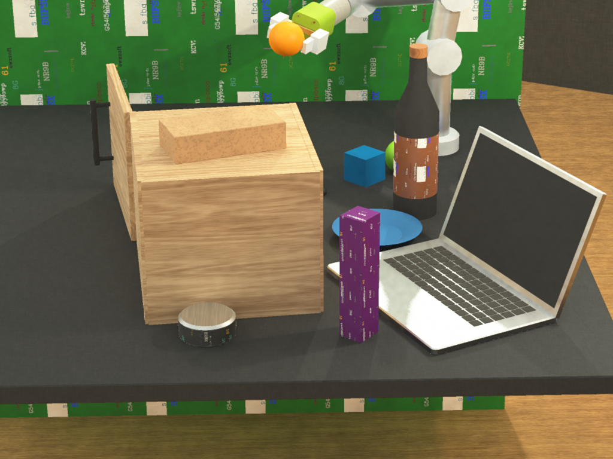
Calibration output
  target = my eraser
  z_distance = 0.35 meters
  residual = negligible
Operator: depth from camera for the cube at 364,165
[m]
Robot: 2.8 meters
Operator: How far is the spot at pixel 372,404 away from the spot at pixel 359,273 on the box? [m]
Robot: 1.4 meters
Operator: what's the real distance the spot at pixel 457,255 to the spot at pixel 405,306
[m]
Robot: 0.2 meters
